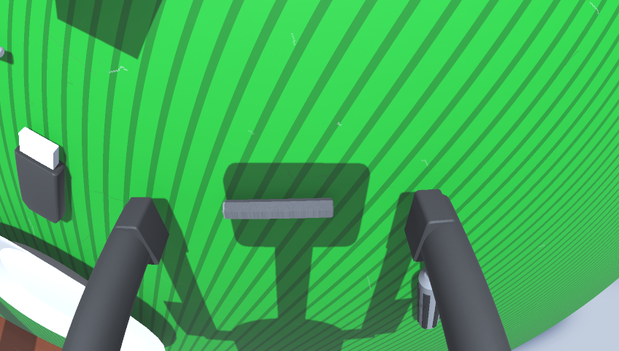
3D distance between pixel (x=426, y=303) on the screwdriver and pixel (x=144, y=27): 0.171 m
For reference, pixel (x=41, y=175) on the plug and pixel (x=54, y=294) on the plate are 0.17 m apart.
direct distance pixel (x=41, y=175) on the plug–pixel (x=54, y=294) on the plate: 0.17 m
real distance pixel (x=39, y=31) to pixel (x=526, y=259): 0.278 m
